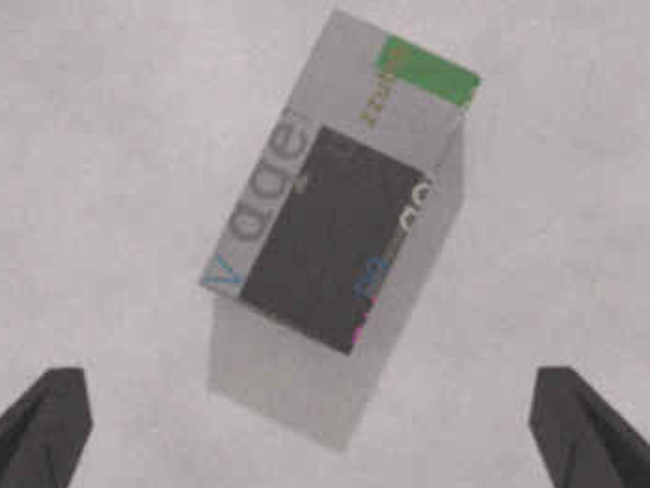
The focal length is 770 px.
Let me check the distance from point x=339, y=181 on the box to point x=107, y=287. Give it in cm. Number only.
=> 6.8
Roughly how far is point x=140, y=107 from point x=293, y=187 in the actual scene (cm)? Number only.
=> 5.6
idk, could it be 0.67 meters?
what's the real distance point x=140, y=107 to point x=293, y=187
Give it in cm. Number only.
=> 5.6
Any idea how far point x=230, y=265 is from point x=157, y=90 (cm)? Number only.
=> 6
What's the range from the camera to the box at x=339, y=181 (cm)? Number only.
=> 17.5
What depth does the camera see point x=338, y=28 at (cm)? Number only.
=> 18
